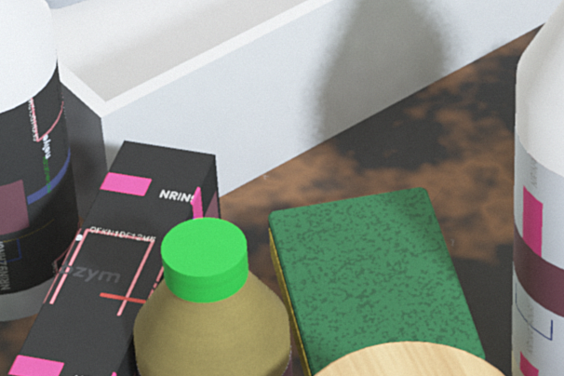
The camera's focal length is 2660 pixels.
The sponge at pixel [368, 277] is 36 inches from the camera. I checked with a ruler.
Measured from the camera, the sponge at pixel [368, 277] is 36 inches away.
